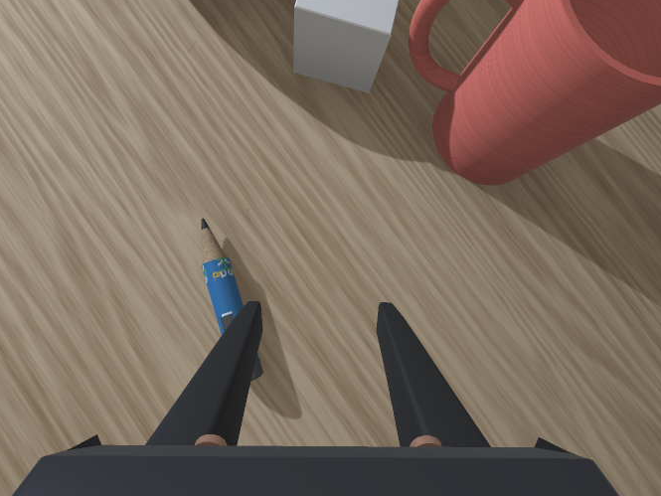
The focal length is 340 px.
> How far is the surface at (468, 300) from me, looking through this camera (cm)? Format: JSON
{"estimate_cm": 19.9}
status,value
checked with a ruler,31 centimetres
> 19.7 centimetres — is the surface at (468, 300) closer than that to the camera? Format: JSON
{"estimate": false}
